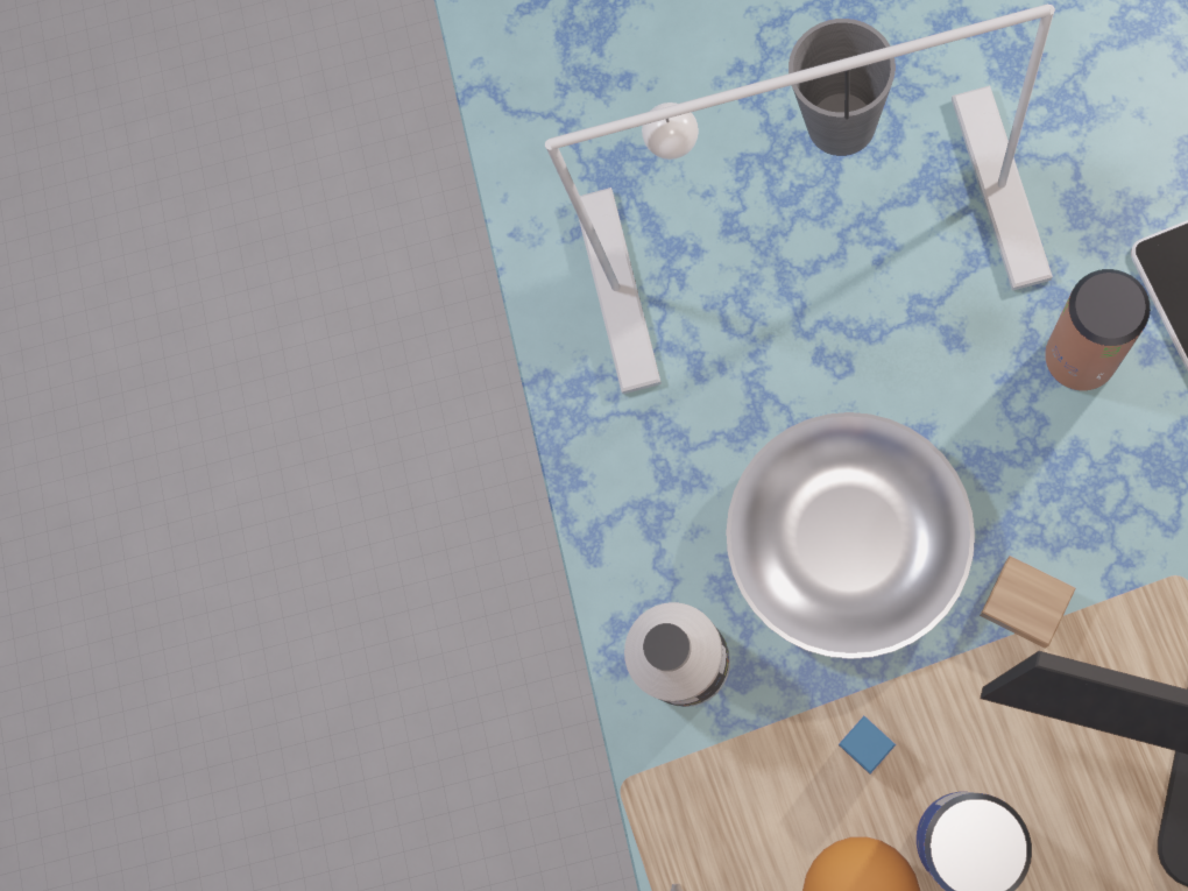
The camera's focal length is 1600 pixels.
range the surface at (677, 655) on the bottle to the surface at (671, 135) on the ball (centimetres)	32.9
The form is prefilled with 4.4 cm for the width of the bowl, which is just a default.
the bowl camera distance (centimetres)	115.9
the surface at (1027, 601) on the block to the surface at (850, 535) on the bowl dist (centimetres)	13.4
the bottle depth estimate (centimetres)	102.1
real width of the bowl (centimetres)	17.3
